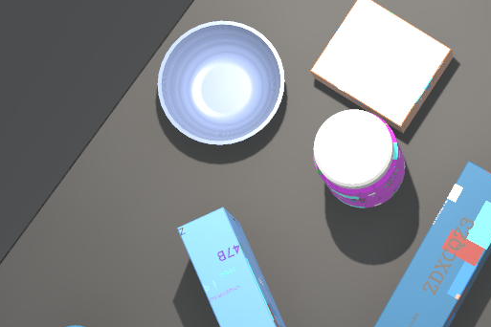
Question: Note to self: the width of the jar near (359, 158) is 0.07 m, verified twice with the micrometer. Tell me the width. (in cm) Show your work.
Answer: Actual size ≈ 7.0 cm (from the question)
No estimate is needed, so the answer is 7.0 cm.
